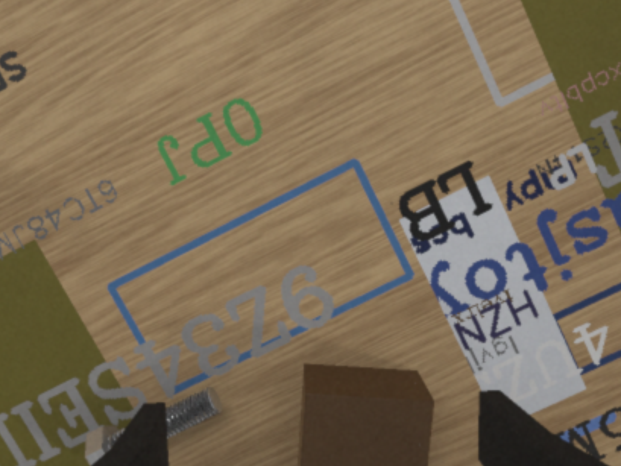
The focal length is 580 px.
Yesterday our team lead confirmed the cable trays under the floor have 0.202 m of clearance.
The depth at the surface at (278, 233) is 0.196 m.
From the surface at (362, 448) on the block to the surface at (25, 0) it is 0.178 m.
